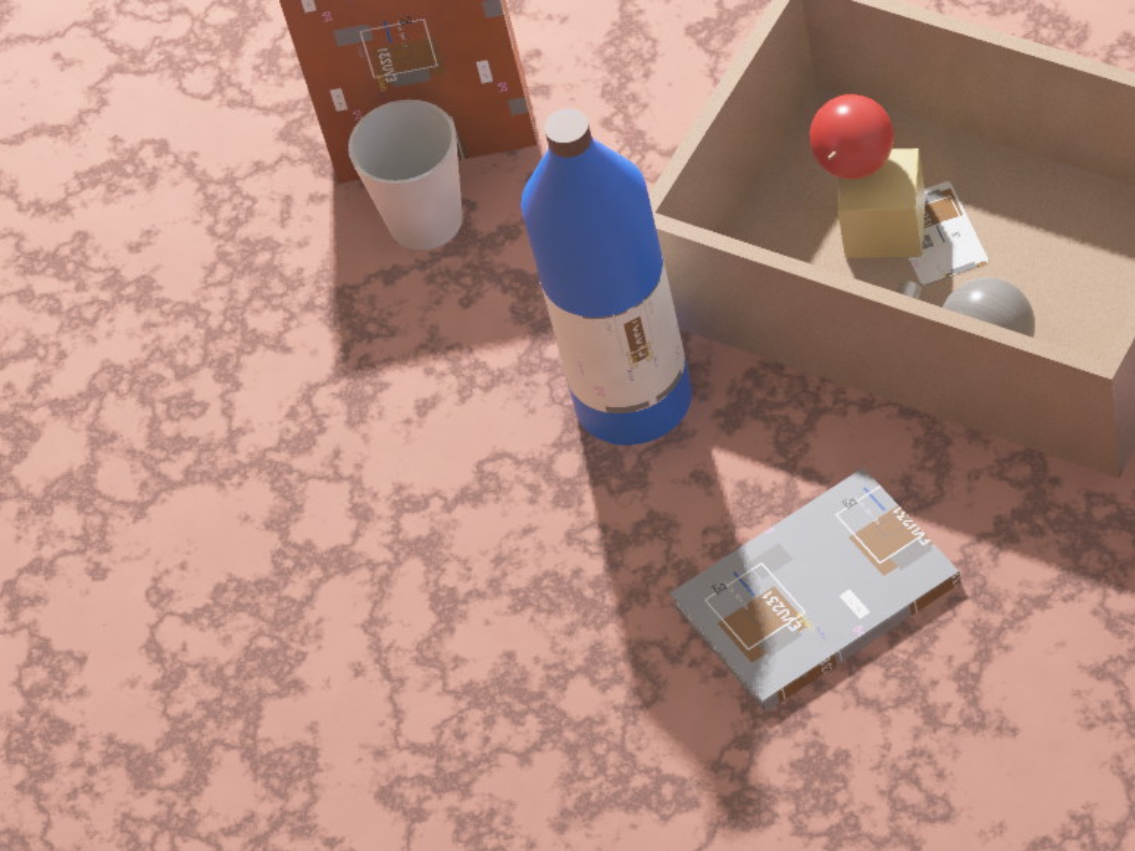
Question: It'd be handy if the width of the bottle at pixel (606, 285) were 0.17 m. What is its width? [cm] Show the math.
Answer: Depth ~ 279.0 cm
Edge pixels: (543, 291), (662, 261)
Apparent span = sqrt((662 - 543)**2 + (291 - 261)**2) = 123 px
Focal length ~ 4000 px
Real span = depth * apparent span / focal length = 279.0 * 123 / 4000 = 8.6 cm
